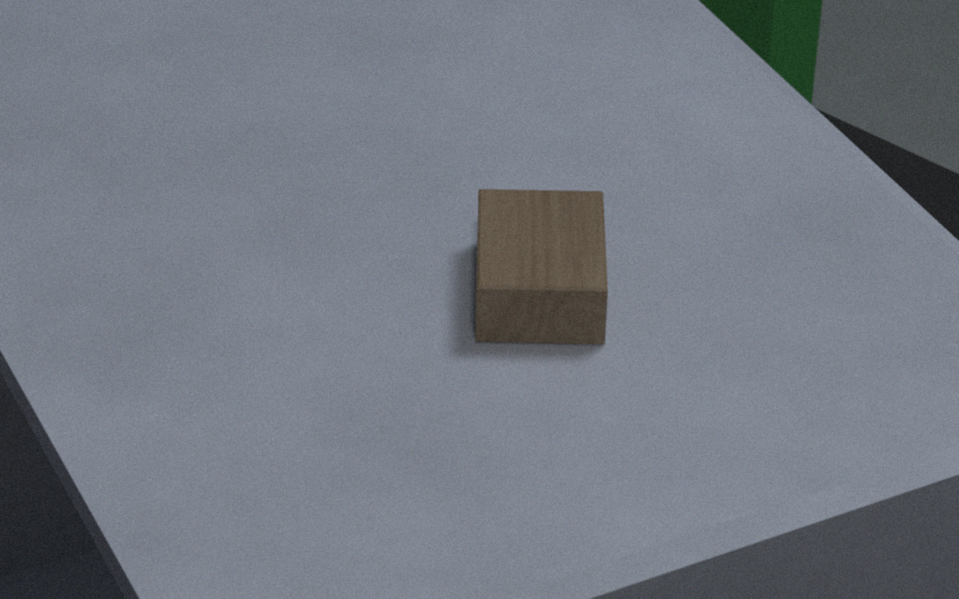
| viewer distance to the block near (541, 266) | 68.1 cm |
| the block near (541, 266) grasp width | 3.4 cm |
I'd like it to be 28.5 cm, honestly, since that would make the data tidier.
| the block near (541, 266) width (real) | 3.4 cm |
